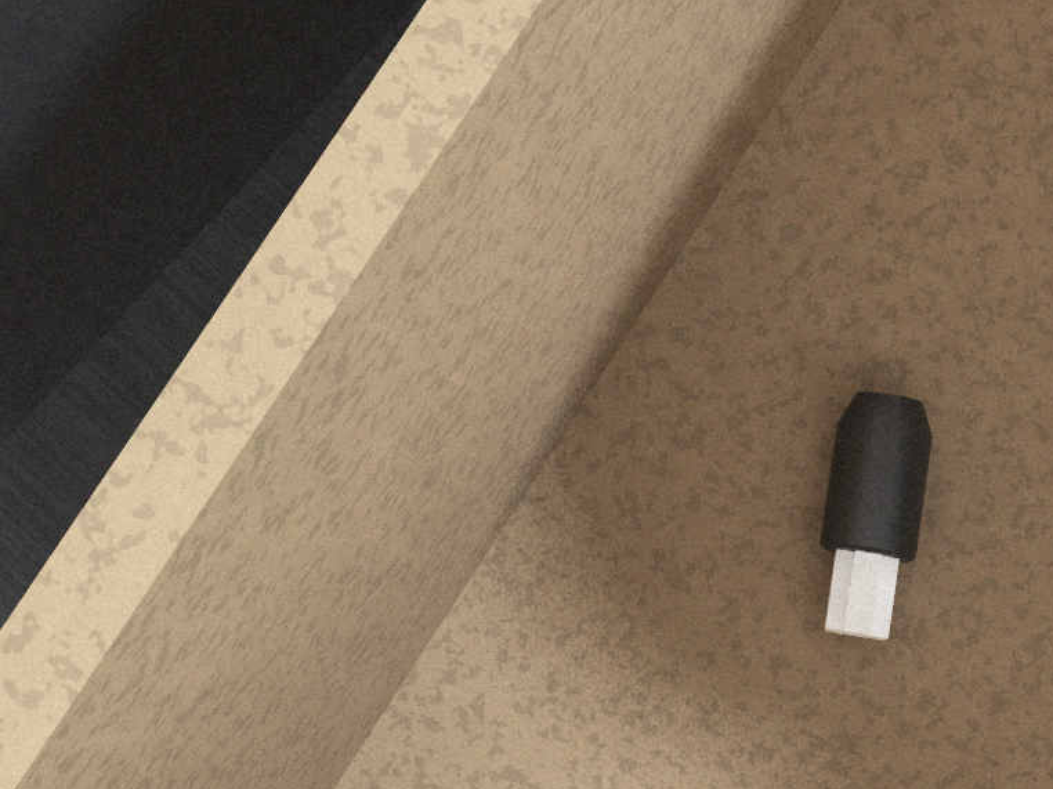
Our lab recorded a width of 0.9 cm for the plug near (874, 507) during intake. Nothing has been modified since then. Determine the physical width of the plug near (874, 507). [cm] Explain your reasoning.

Real span = 0.9 cm (as stated)
So the width is 0.9 cm.
